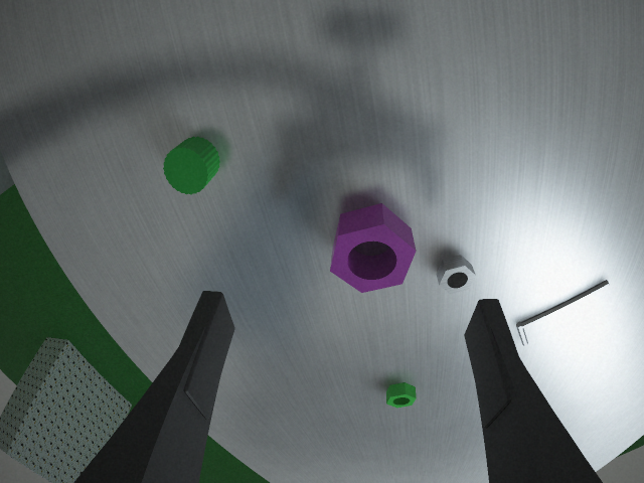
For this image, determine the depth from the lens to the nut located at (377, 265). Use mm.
About 148mm.
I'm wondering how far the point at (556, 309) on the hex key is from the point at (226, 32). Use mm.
About 219mm.
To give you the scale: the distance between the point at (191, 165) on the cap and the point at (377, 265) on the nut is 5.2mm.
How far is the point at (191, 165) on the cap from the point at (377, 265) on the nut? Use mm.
That 5.2mm doesn't fit this picture. I'd estimate 90mm.
